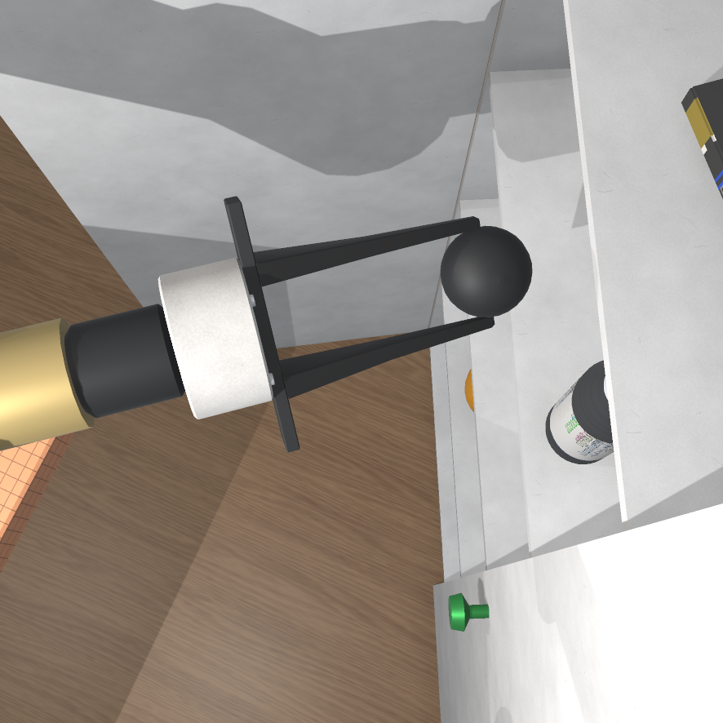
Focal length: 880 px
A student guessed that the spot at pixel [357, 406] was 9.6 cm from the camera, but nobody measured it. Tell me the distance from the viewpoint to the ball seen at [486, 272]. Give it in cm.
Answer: 37 cm
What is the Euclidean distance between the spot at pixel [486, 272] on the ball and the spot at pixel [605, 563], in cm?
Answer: 12.5 cm
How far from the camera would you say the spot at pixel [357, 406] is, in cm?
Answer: 123.2 cm
